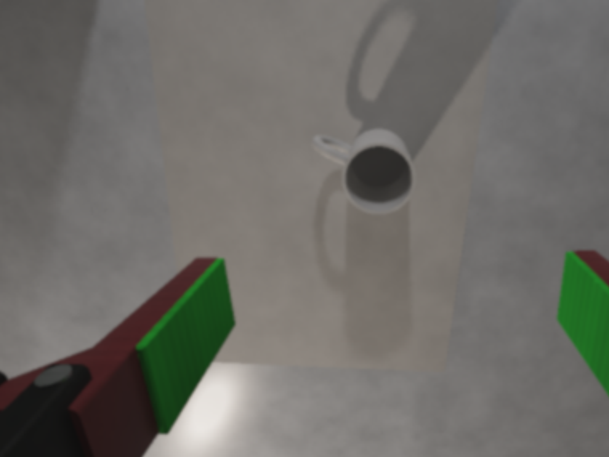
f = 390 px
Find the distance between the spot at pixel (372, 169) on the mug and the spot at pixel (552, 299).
27.8 centimeters.
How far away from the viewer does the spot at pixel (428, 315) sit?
47.6 centimeters.
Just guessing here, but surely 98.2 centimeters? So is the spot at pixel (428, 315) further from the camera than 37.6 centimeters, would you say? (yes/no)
Yes.
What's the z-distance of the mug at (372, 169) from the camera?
41.6 centimeters.
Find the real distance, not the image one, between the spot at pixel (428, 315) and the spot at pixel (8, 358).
54.2 centimeters.
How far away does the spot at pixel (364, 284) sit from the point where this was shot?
47.5 centimeters.
